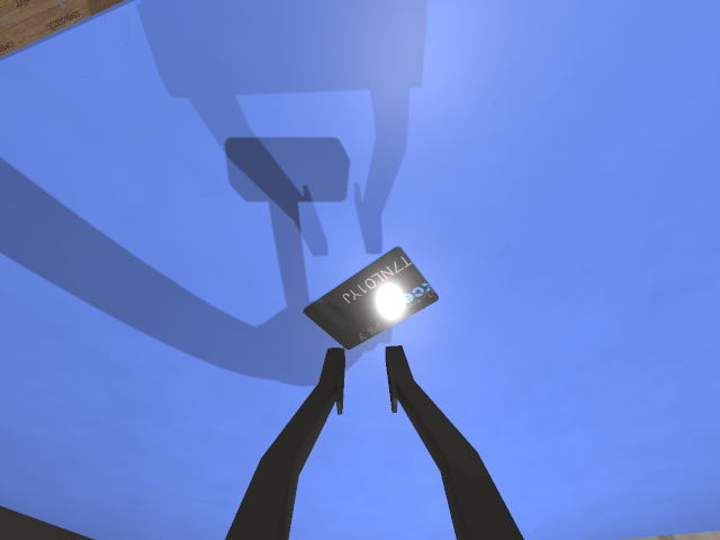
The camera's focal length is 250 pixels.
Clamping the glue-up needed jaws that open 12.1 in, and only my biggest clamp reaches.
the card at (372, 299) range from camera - 7.1 in
